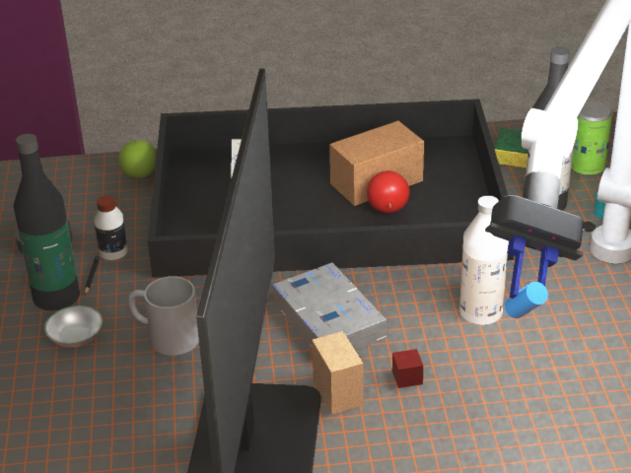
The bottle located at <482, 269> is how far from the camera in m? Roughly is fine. Roughly 1.9 metres.
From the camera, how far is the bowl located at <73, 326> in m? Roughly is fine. Roughly 2 metres.
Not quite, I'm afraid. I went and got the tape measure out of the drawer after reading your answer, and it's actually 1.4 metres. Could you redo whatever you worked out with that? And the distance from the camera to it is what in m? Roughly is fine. 1.4 metres.
